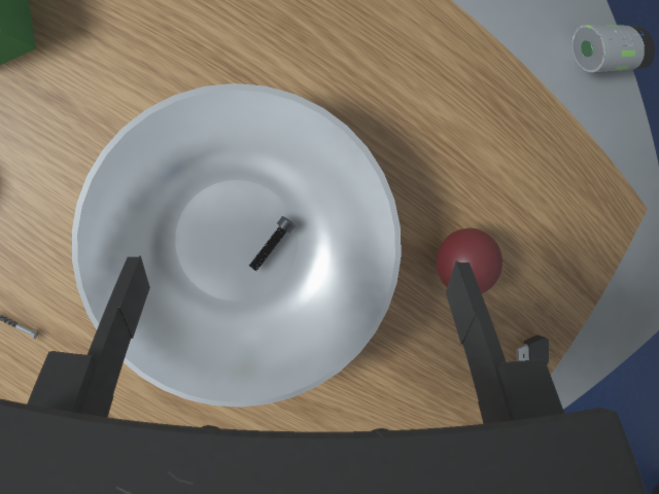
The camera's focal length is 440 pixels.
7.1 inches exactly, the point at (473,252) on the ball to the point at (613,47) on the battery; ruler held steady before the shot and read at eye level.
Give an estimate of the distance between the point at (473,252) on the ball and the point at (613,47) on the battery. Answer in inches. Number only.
7.1
